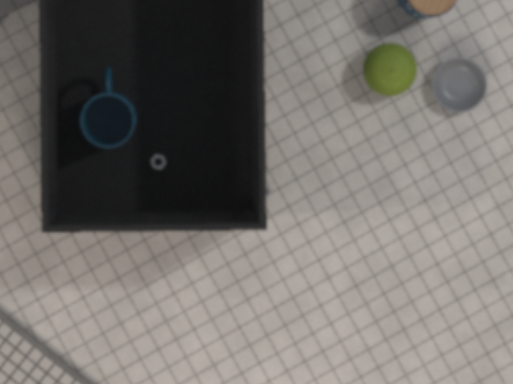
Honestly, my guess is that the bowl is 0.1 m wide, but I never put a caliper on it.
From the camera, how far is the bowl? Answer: around 2.7 m
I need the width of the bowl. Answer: around 0.08 m
